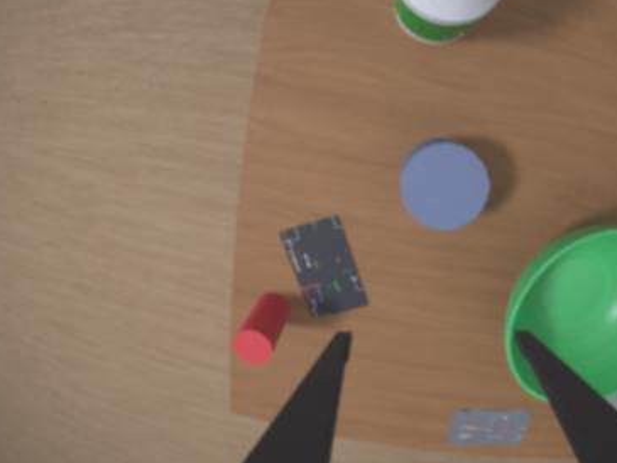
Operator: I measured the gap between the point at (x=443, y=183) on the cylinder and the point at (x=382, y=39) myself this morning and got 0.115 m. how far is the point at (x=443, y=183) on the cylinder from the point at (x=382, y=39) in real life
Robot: 0.115 m
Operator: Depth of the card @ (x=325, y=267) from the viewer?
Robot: roughly 0.343 m
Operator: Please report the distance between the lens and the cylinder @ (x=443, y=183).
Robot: roughly 0.265 m
